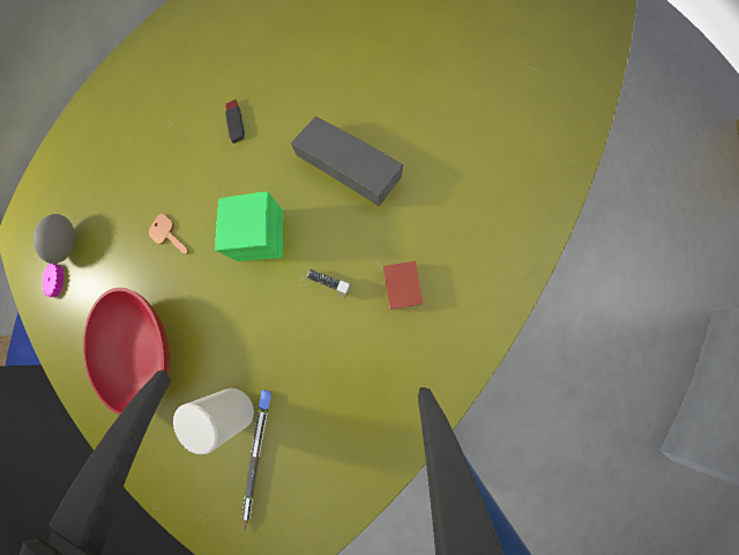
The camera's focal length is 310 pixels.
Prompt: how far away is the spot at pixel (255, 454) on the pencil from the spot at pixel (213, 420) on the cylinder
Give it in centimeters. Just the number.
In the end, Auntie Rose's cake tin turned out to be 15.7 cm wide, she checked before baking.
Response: 7.1

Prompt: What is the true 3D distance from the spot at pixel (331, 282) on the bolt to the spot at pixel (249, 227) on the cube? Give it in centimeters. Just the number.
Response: 7

